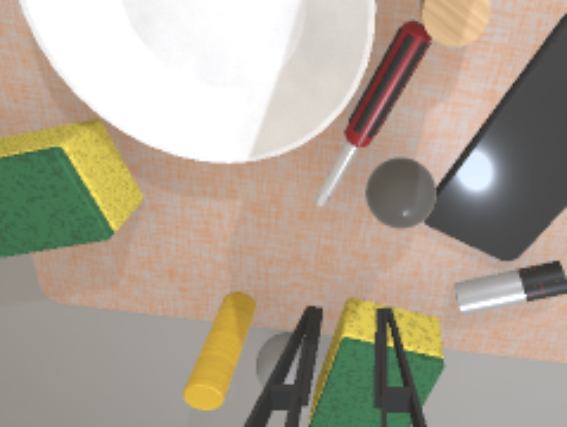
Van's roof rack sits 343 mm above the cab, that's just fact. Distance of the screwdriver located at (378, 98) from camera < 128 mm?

nope

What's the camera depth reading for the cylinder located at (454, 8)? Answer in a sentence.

The depth is 171 mm.

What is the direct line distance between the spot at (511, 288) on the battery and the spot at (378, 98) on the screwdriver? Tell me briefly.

Just about 155 mm.

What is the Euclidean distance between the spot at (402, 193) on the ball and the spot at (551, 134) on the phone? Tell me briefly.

Roughly 89 mm in a straight line.

